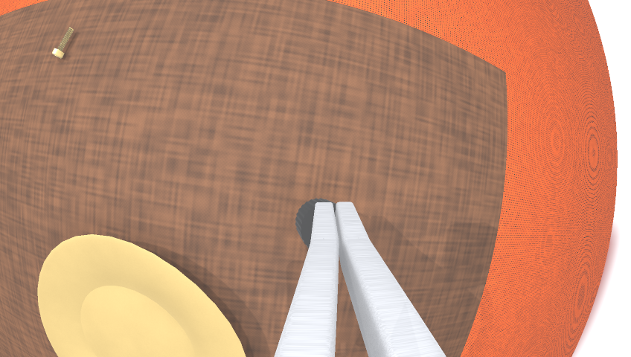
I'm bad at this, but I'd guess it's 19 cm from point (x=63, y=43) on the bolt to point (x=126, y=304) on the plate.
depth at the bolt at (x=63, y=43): 10 cm
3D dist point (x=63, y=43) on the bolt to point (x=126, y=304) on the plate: 18 cm
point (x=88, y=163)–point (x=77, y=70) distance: 6 cm
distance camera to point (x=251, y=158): 14 cm
